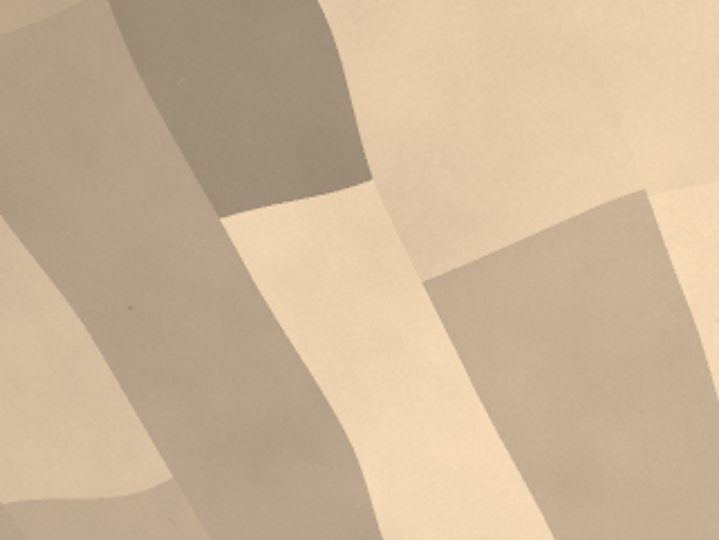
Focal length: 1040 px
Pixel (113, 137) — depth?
about 21.8 cm
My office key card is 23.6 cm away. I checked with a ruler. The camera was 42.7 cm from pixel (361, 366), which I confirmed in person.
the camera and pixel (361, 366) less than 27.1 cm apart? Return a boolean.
false
